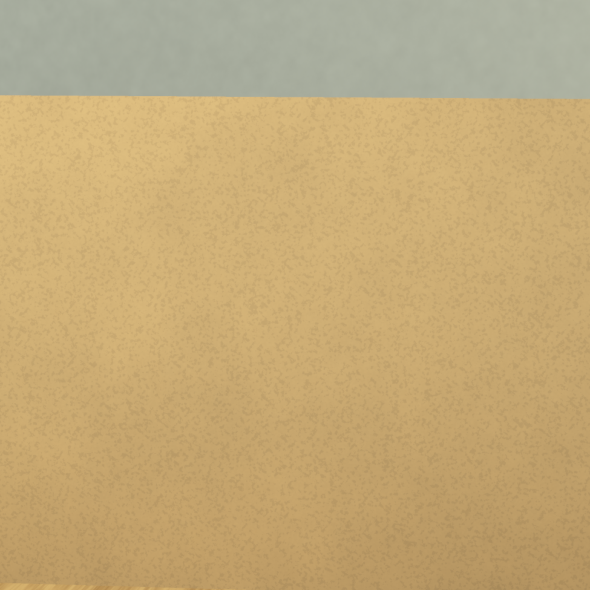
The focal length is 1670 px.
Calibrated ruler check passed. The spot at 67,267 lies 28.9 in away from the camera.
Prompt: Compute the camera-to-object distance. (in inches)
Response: 28.9 in

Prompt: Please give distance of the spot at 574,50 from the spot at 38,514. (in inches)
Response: approximately 153.5 in

